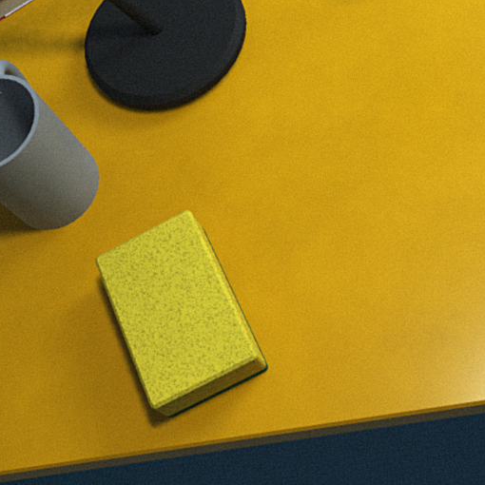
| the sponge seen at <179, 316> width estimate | 2.9 inches |
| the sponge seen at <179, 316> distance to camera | 21.8 inches |
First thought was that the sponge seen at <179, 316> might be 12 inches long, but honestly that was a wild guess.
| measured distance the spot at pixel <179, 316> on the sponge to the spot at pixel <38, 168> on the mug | 5.3 inches |
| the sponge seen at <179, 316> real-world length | 4.5 inches |
